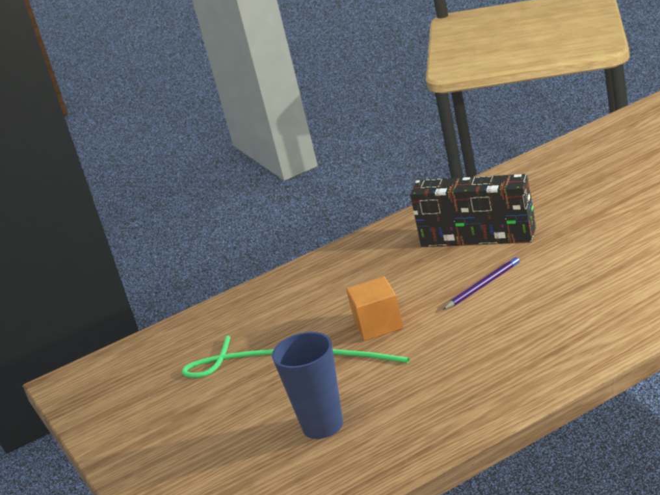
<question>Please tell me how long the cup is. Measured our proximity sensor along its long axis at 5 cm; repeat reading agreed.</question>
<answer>around 12 cm</answer>
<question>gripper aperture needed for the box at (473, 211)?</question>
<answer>around 10 cm</answer>
